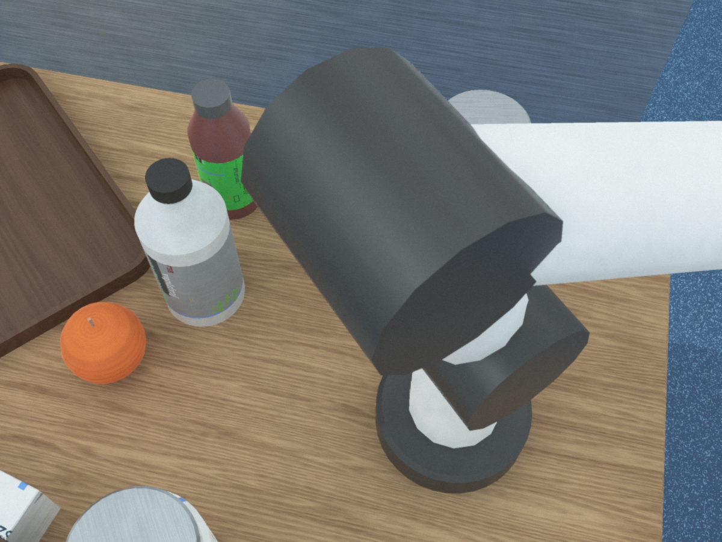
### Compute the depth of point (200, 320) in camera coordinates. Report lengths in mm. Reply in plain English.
The camera is 657mm from point (200, 320).

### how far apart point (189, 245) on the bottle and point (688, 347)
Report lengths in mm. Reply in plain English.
About 1169mm.

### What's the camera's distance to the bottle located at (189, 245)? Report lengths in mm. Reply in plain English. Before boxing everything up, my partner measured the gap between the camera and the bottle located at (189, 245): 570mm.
From what you told me, 570mm.

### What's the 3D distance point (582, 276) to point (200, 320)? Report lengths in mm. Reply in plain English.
Straight line: 394mm.

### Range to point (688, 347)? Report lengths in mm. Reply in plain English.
The depth is 1473mm.

